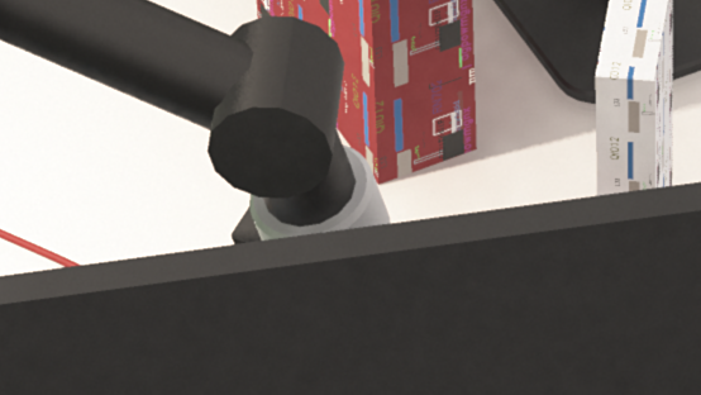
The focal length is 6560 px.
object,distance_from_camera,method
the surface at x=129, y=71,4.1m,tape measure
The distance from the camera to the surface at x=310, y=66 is 4.1m.
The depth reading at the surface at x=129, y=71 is 4.1m.
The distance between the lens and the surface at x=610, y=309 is 3.95m.
